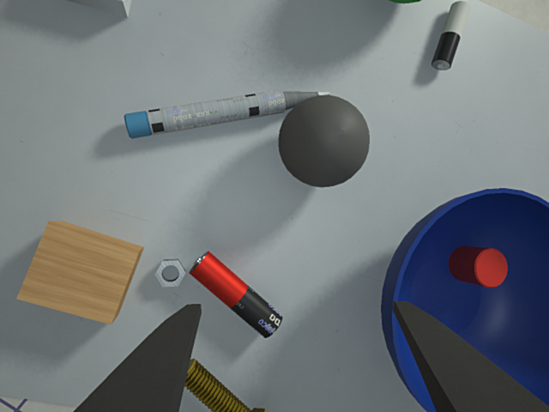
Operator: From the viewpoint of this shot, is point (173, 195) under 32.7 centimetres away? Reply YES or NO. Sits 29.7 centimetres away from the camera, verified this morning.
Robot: YES.
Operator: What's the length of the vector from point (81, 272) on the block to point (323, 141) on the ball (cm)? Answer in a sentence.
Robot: As the crow flies, point (81, 272) on the block to point (323, 141) on the ball is 18.9 centimetres.
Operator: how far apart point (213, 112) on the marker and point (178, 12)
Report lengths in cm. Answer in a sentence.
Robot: From point (213, 112) on the marker to point (178, 12) it is 9.1 centimetres.
